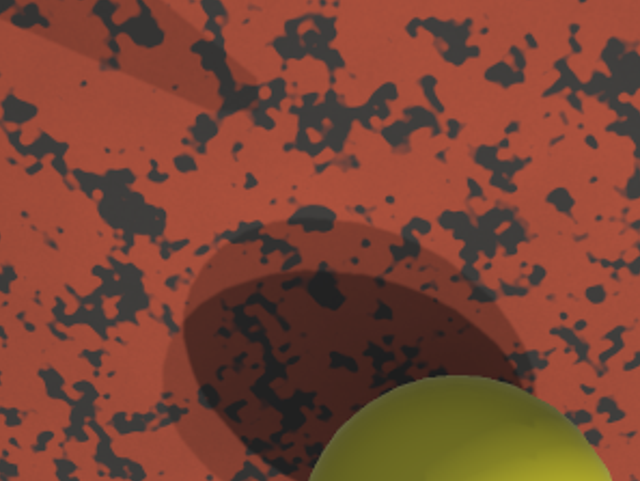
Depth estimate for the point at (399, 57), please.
187 millimetres

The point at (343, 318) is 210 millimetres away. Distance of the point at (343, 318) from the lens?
210 millimetres

